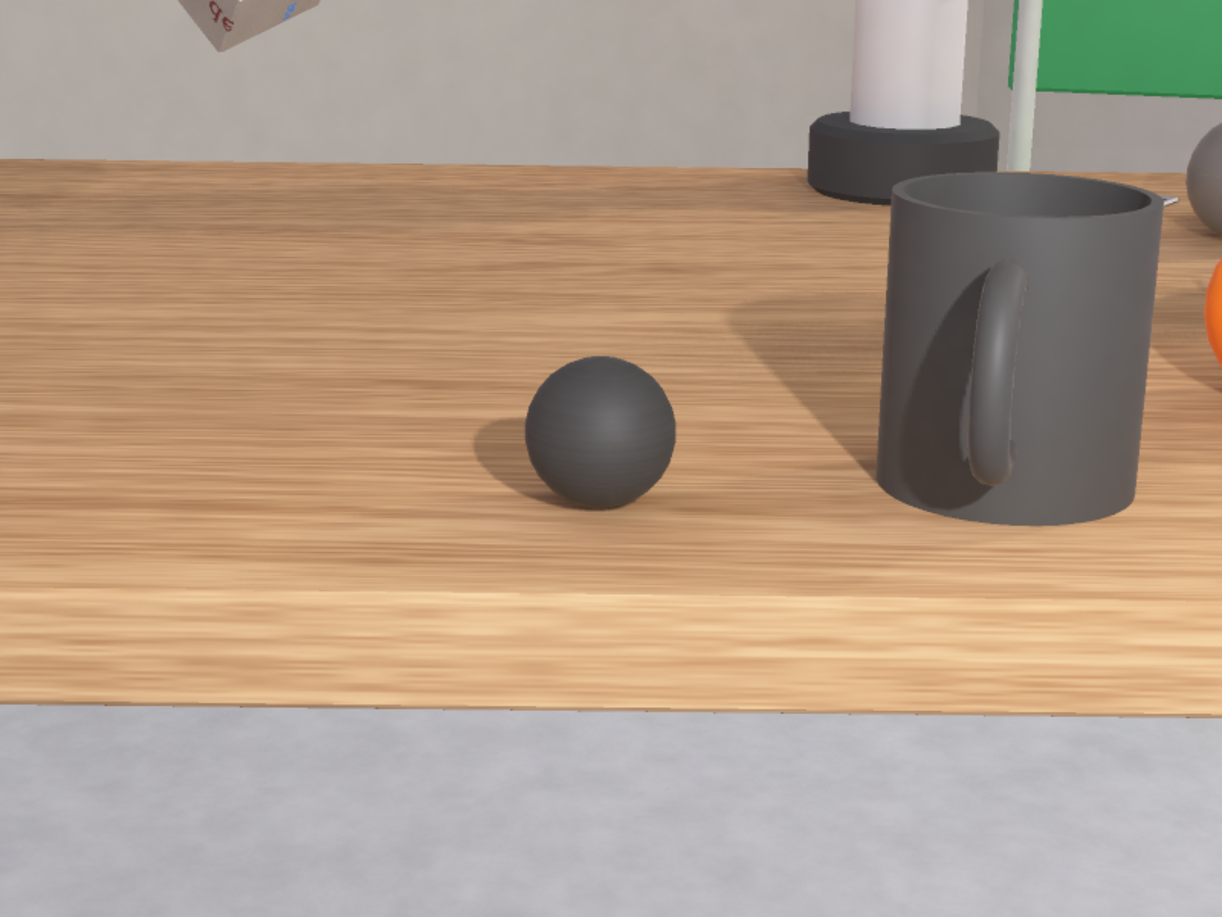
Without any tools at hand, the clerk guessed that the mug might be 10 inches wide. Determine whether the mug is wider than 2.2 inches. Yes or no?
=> yes
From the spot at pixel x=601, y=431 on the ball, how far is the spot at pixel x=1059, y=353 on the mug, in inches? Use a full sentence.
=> In the real scene, the spot at pixel x=601, y=431 on the ball and the spot at pixel x=1059, y=353 on the mug are separated by 4.6 inches, point to point.
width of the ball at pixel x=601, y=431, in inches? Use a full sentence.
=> In reality, the ball at pixel x=601, y=431 is 1.5 inches wide.
